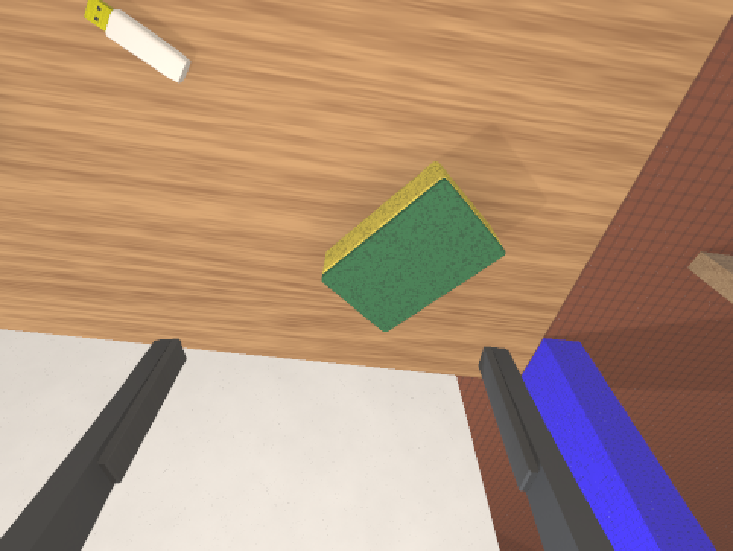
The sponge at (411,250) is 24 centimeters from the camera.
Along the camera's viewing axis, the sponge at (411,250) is 24 centimeters out.
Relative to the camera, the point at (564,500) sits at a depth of 8 centimeters.
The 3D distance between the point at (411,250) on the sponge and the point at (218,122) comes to 14.6 centimeters.
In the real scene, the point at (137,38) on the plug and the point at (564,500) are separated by 26.8 centimeters, point to point.
